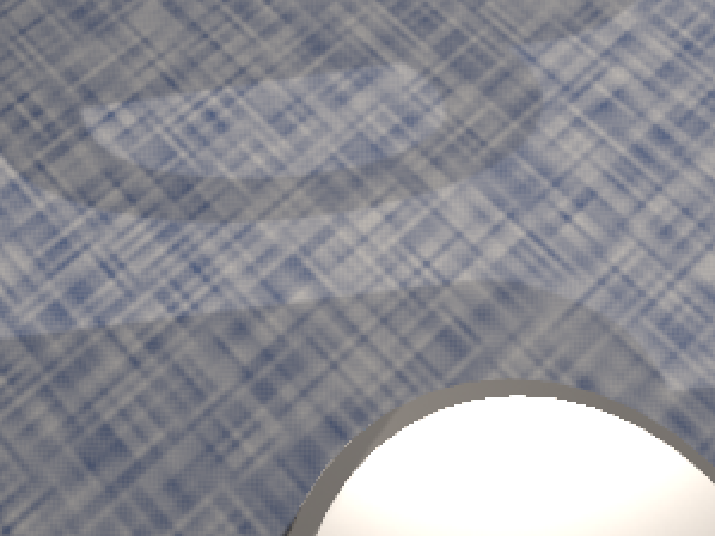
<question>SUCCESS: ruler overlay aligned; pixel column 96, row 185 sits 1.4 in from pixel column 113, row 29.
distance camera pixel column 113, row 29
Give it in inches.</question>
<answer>7.8</answer>
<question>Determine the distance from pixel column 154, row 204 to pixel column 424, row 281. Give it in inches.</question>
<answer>2.1</answer>
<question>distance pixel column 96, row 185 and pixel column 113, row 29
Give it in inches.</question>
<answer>1.4</answer>
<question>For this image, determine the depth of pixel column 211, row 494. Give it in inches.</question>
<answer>6.7</answer>
